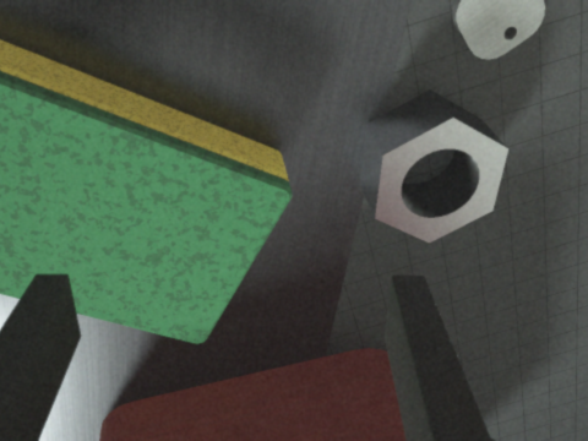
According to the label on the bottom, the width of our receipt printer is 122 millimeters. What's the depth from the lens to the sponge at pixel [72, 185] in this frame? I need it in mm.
The camera is 166 millimeters from the sponge at pixel [72, 185].
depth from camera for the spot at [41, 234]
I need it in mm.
Depth: 174 millimeters.
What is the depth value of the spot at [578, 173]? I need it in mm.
Looks like 222 millimeters.
